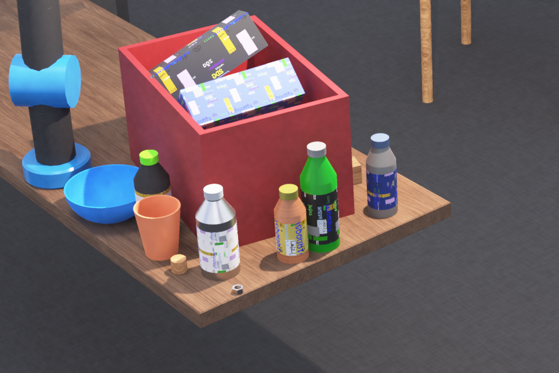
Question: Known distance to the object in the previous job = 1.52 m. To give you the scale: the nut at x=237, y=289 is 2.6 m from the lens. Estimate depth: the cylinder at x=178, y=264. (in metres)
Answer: about 2.65 m

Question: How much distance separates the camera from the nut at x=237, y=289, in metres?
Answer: 2.6 m

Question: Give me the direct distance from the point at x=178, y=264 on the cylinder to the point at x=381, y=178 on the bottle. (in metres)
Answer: about 0.35 m

